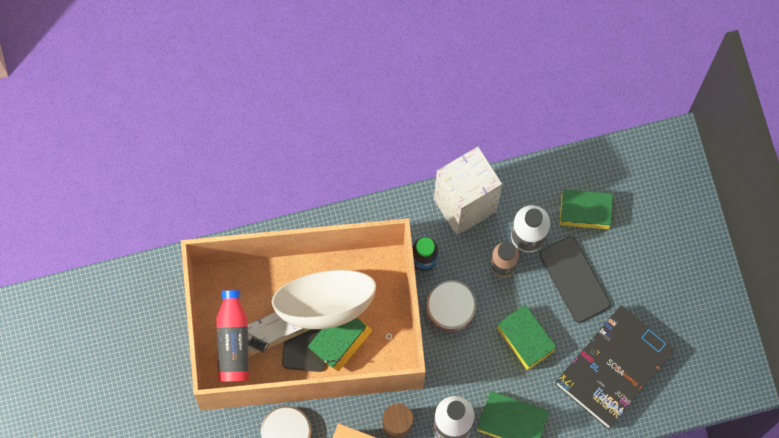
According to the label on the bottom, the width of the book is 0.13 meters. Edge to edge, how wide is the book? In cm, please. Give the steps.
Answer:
Physical span ≈ 13.0 cm (from the question)
So the width is 13.0 cm.
